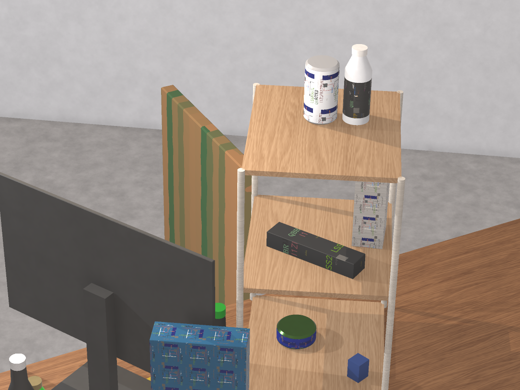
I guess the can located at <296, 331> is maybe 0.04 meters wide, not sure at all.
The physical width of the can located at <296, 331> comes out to 0.08 meters.
